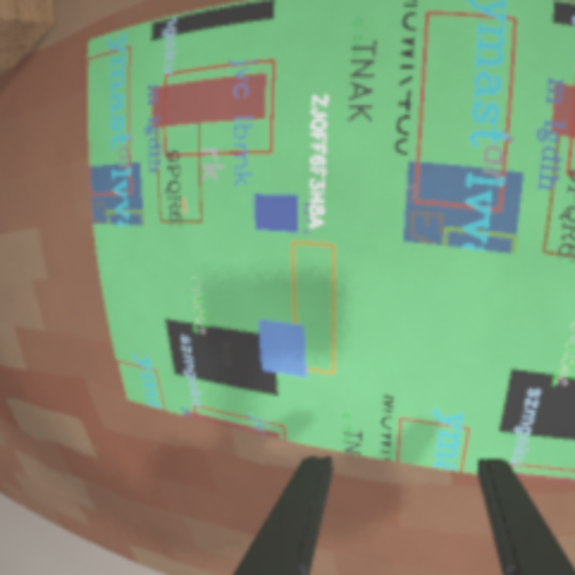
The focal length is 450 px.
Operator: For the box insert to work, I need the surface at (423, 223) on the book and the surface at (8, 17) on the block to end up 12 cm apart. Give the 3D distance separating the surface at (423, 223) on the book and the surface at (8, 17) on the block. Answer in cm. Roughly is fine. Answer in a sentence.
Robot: The direct distance between the surface at (423, 223) on the book and the surface at (8, 17) on the block works out to 21 cm.
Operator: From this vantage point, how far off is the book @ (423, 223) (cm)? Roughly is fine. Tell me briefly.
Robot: Measured from the camera, the book @ (423, 223) is 12 cm away.
